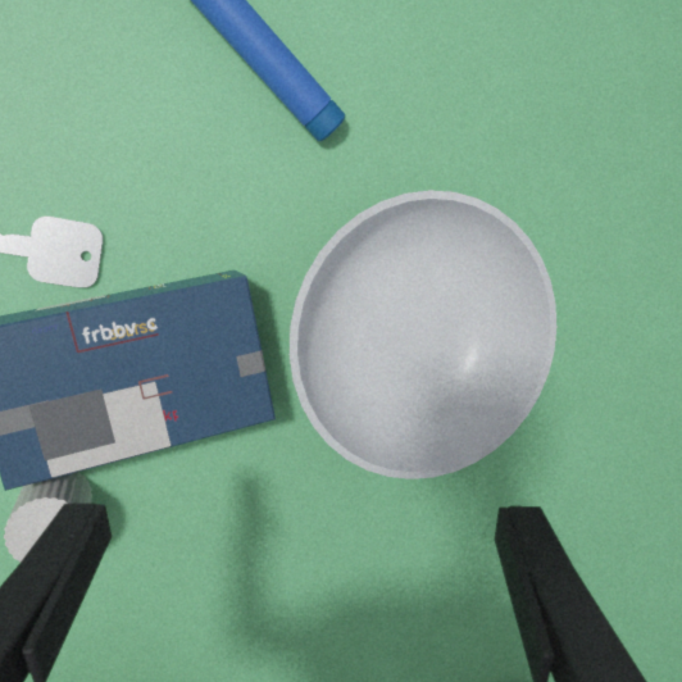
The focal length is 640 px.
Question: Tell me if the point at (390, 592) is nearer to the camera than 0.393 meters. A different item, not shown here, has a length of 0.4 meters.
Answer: yes

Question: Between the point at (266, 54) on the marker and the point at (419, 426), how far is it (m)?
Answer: 0.163 meters

